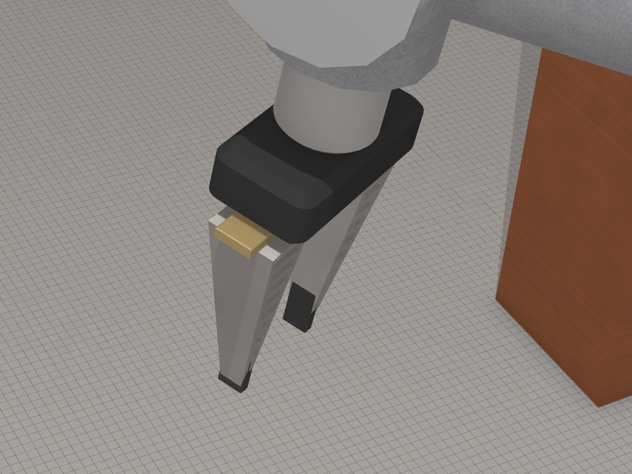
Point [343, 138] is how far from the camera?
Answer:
It's about 0.761 m away.
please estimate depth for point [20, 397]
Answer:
Somewhere near 2.361 m.
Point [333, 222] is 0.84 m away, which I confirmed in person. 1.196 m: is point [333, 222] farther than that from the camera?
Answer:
nope
